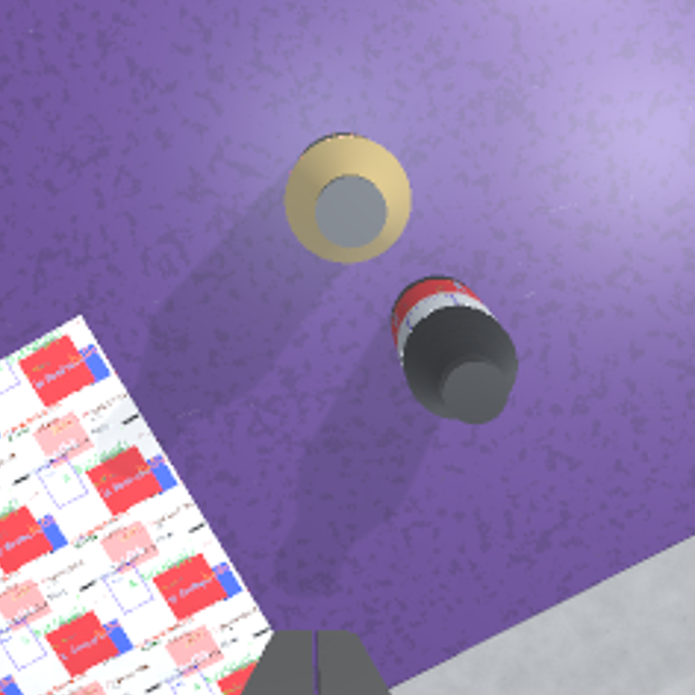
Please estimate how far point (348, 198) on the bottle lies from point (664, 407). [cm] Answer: About 31.7 centimeters, straight-line.
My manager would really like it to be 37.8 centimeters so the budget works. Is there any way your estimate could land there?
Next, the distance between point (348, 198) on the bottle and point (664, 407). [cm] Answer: They're about 31.7 centimeters apart.
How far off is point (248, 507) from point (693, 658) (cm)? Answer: It's about 132.4 centimeters.
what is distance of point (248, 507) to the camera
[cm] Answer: I'd estimate 64.7 centimeters.
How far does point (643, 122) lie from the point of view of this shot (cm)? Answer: Around 59.6 centimeters.
